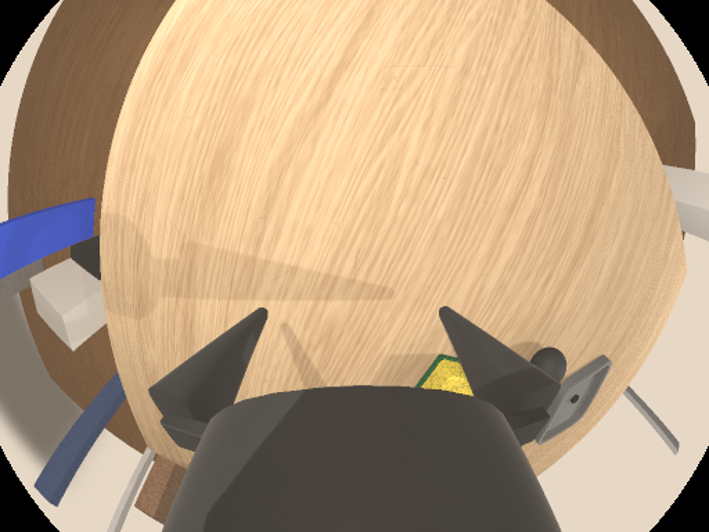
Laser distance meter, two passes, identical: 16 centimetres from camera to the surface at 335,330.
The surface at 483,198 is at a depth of 13.4 centimetres.
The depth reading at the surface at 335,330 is 16 centimetres.
